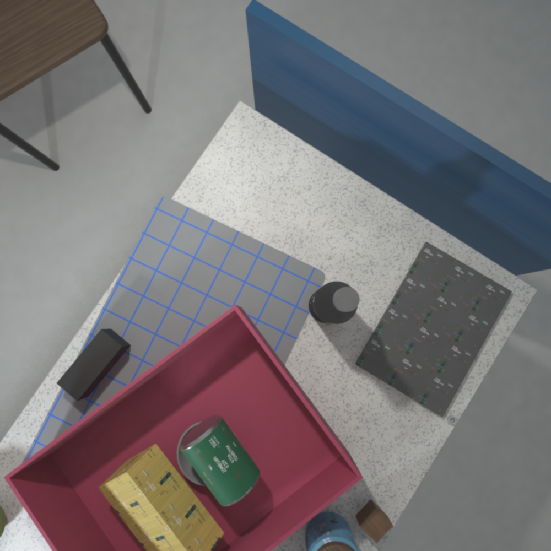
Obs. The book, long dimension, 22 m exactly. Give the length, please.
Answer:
That 22 m doesn't fit this picture. I'd estimate 0.241 m.
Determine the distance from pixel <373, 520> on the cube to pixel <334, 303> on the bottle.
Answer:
0.387 m
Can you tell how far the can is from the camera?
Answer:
0.642 m
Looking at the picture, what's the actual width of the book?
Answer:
0.167 m
